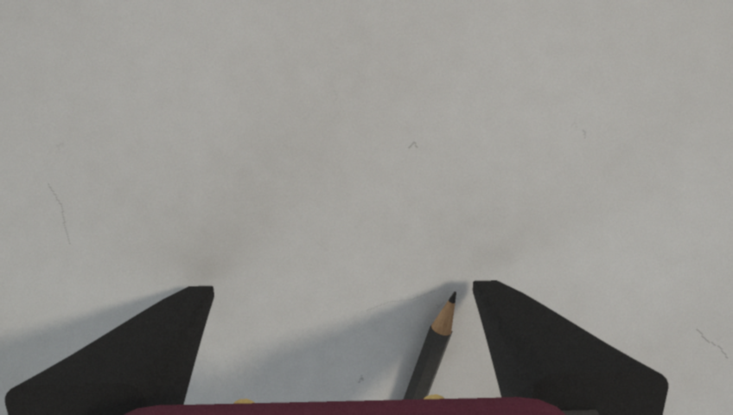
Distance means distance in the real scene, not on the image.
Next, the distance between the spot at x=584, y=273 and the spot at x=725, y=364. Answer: About 6.2 cm.
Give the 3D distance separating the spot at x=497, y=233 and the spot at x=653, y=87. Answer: Estimated: 5.6 cm.
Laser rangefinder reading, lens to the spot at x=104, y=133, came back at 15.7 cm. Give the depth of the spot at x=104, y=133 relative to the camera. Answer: Depth: 15.7 cm.
